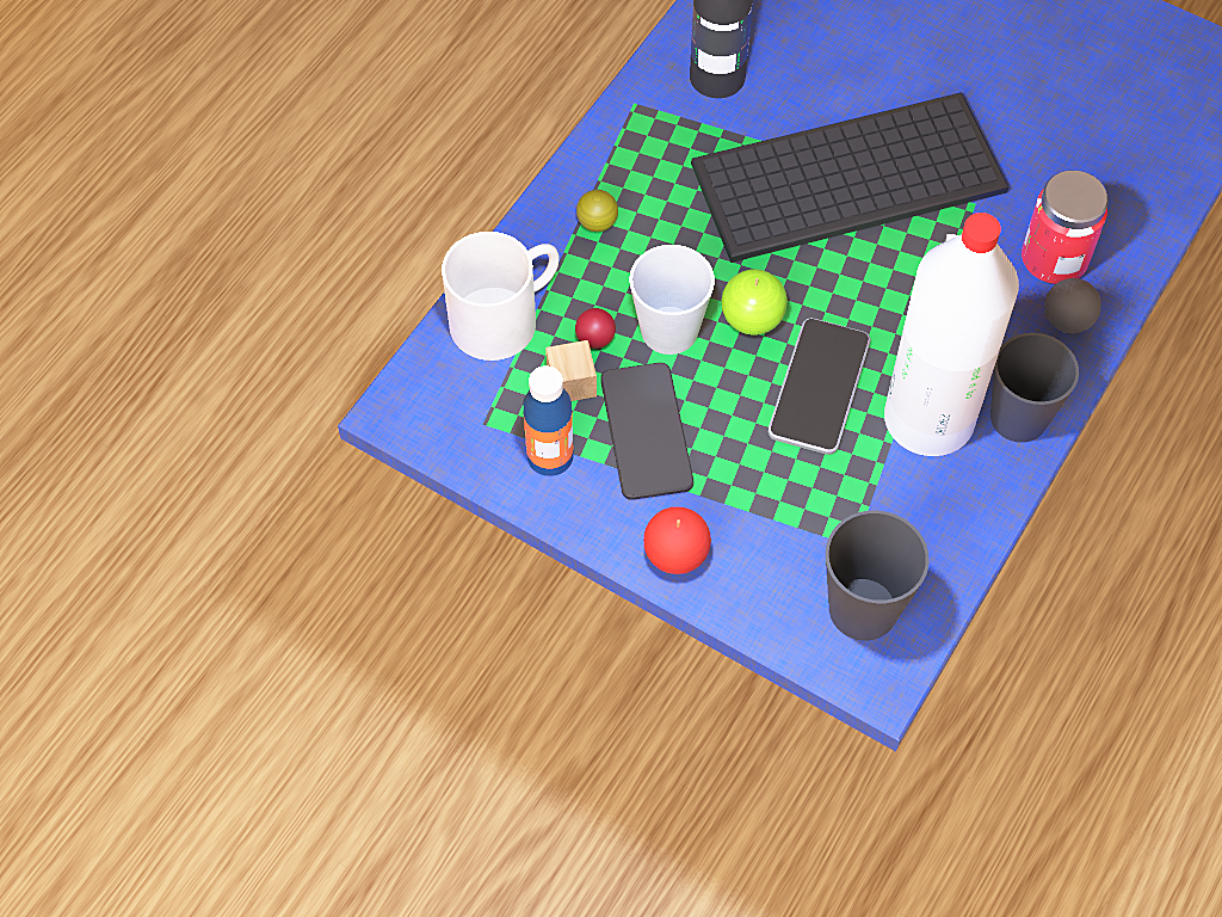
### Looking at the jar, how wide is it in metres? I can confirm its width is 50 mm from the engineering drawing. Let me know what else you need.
0.05 meters

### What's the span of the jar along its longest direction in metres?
0.09 meters

